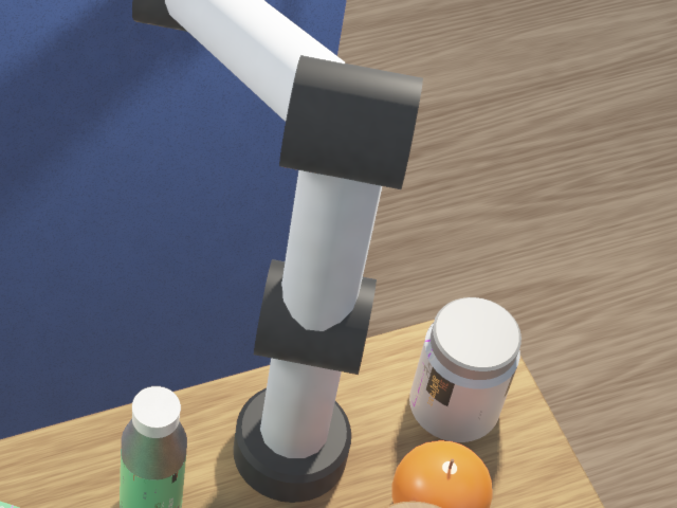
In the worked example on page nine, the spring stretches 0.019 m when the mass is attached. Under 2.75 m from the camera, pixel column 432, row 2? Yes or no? yes
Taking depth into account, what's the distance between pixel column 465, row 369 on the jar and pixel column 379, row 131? 0.31 m
